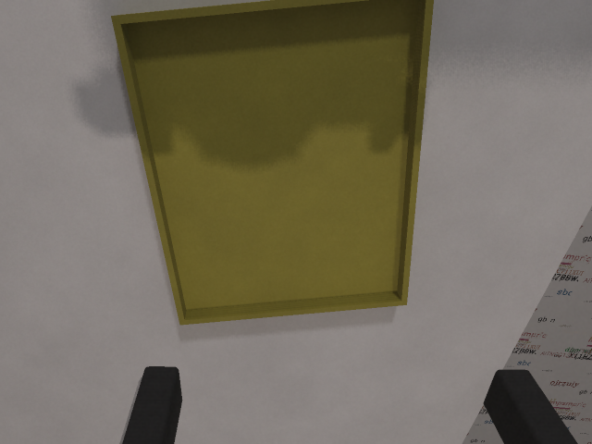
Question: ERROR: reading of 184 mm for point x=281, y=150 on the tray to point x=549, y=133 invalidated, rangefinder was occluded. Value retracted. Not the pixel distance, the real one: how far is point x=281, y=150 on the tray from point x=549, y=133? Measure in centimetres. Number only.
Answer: 14.6

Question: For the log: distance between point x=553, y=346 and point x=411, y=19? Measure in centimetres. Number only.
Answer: 125.3

